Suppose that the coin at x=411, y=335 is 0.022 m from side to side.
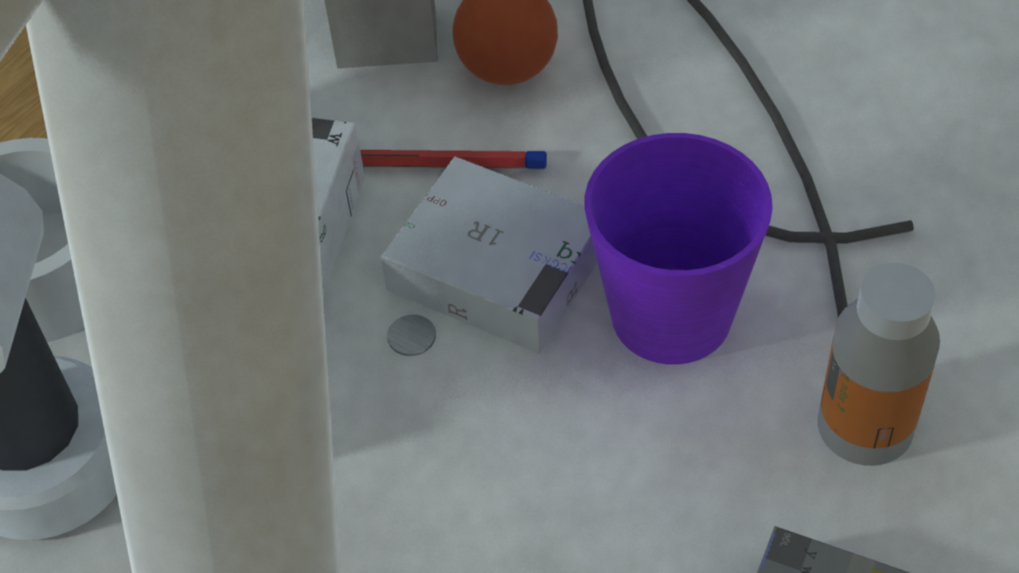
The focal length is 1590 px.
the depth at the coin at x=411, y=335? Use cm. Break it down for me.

Physical span ≈ 2.2 cm (your figure)
Edges: (388, 342), (434, 327)
Span in the image = √((434 - 388)² + (342 - 327)²) = 48 px
Depth = focal length · physical span / span in the image = 1590 · 2.2 / 48 = 72.9 cm
